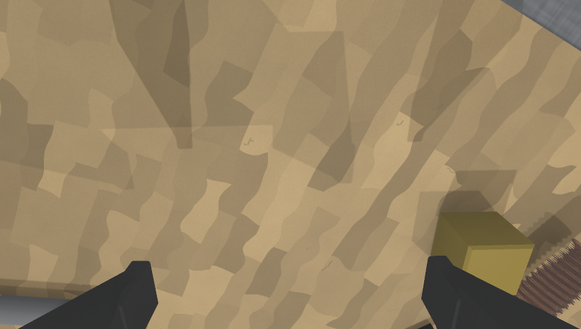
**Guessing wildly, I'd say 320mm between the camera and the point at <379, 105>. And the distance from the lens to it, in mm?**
128

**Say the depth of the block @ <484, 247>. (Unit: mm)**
125

